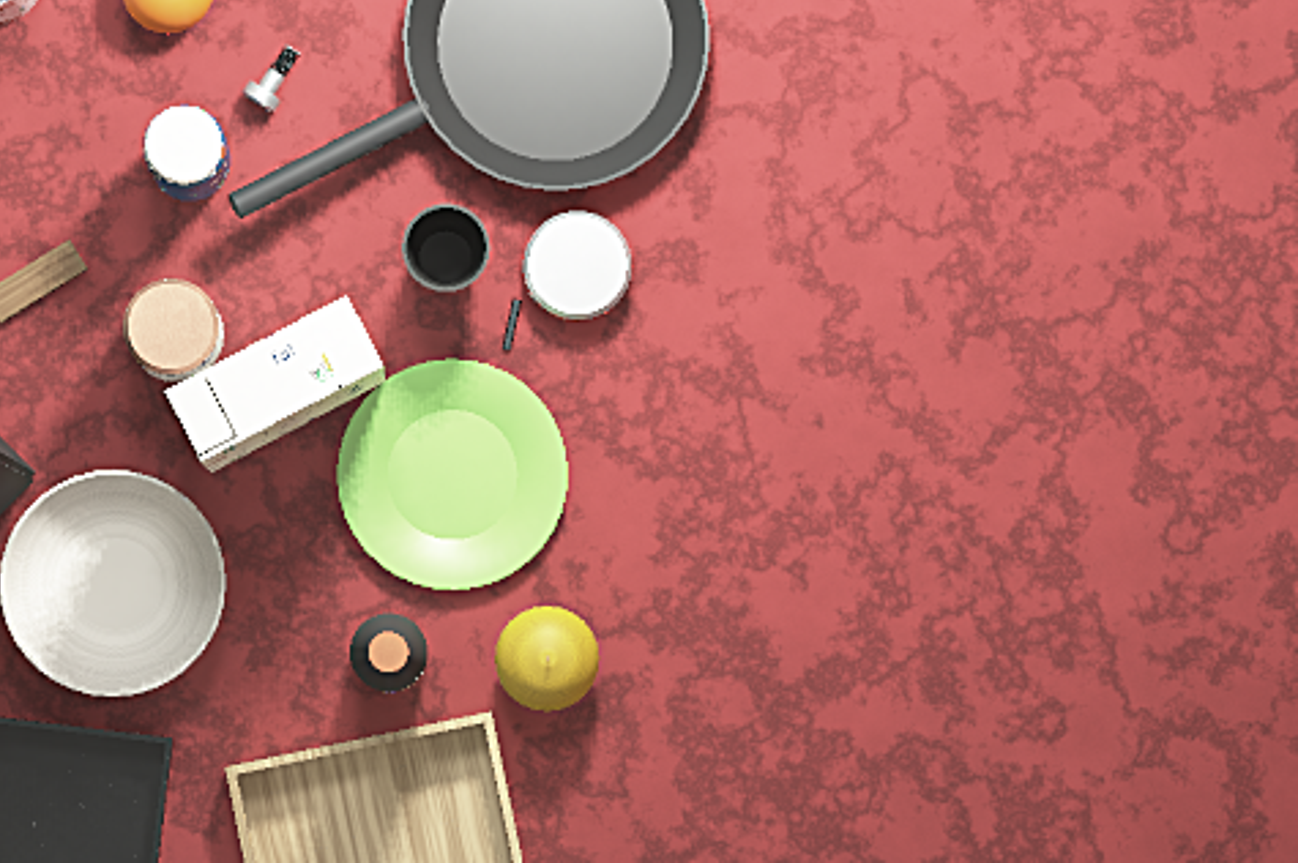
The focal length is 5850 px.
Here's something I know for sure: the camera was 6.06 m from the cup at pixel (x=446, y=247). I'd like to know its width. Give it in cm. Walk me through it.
Distance ≈ 606.0 cm (as stated)
Edges: (403, 248), (487, 248)
Size in pixels = 487 - 403 = 84 px
Real size = distance × size in pixels / focal length = 606.0 × 84 / 5850 = 8.7 cm
